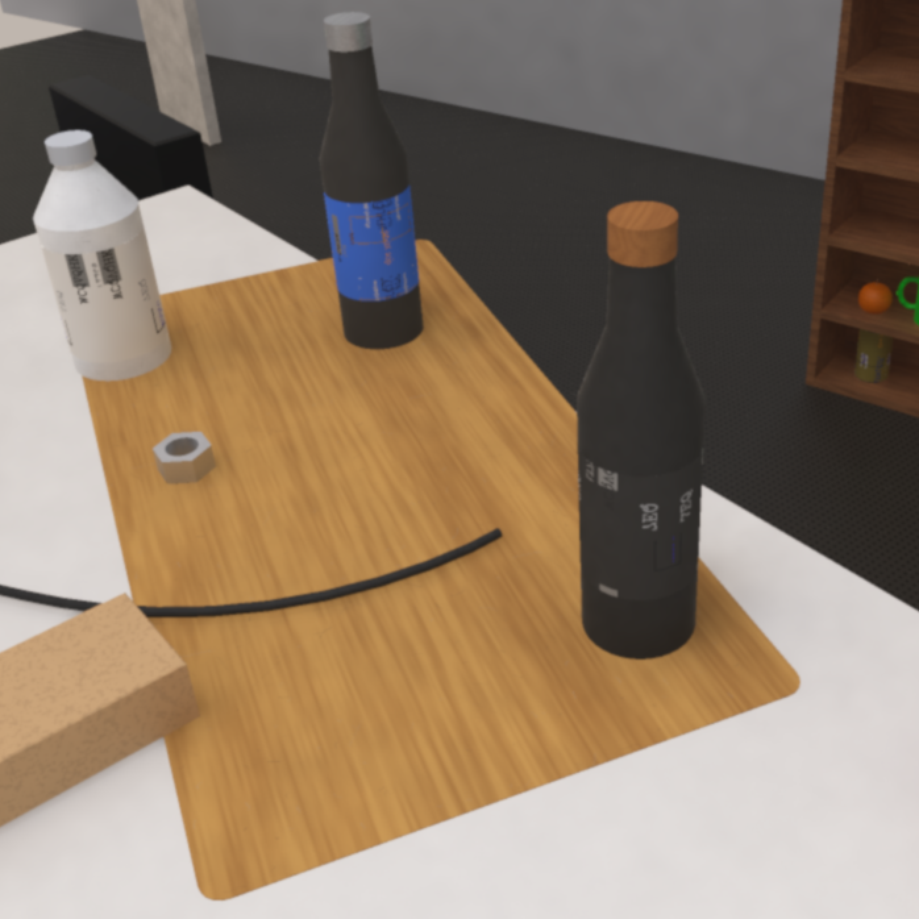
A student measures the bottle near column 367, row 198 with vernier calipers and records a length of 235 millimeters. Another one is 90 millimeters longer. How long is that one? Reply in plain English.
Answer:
It works out to 325 millimeters.
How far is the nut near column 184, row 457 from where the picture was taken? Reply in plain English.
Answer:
Measured from the camera, the nut near column 184, row 457 is 770 millimeters away.
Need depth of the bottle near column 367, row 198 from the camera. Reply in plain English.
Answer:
The bottle near column 367, row 198 sits 842 millimeters from the camera.
